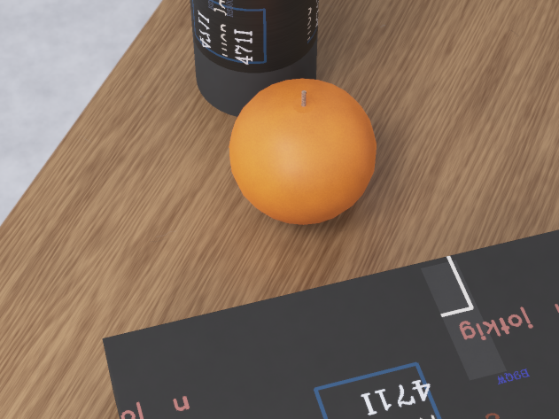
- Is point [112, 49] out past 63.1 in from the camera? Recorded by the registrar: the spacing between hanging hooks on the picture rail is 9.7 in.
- Yep
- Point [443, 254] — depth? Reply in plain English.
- About 28.6 in from the camera.
